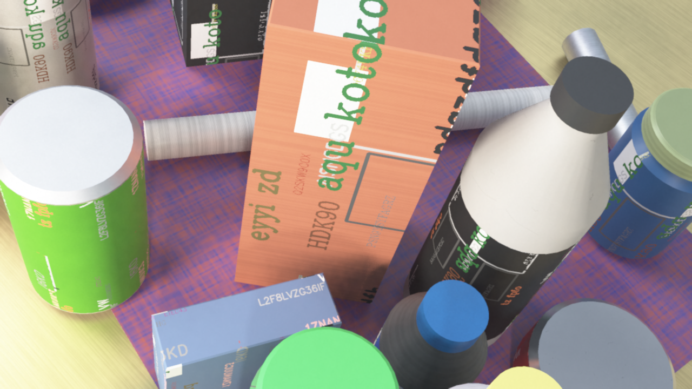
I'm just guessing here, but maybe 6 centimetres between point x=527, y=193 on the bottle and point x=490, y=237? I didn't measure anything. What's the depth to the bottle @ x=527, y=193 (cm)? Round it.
36 centimetres.
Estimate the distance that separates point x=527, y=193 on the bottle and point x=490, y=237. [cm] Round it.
3 centimetres.
